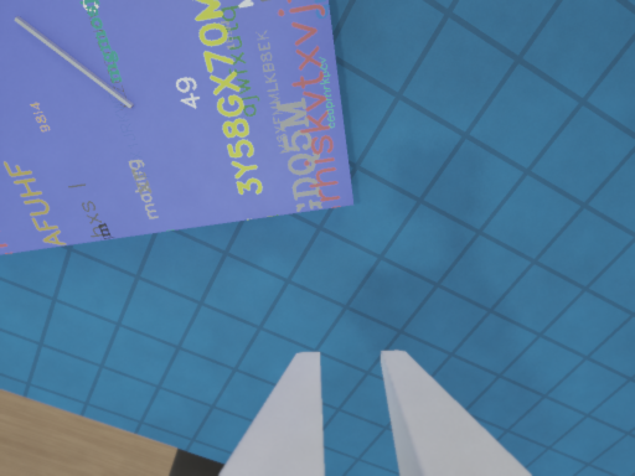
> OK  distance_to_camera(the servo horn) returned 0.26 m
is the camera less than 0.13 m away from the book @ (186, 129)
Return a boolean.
false
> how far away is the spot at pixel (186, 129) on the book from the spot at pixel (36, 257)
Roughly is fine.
0.14 m
